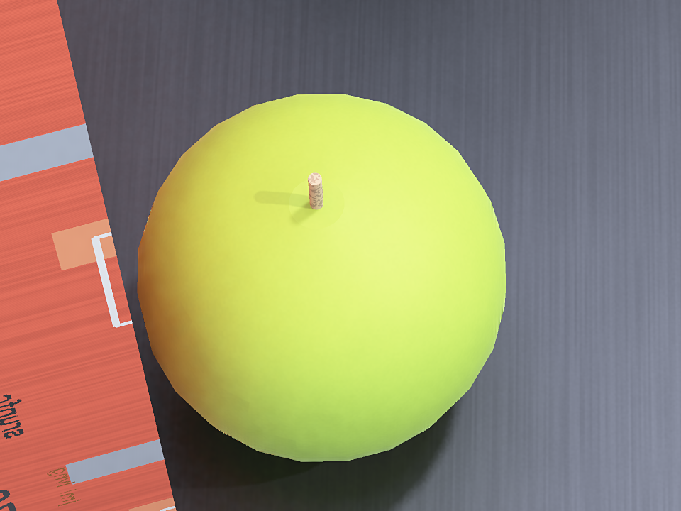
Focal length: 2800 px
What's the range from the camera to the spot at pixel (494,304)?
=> Around 52.7 cm.
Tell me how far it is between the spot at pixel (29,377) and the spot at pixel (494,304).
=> approx 10.7 cm
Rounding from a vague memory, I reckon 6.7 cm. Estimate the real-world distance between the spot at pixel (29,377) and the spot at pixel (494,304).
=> Around 10.7 cm.
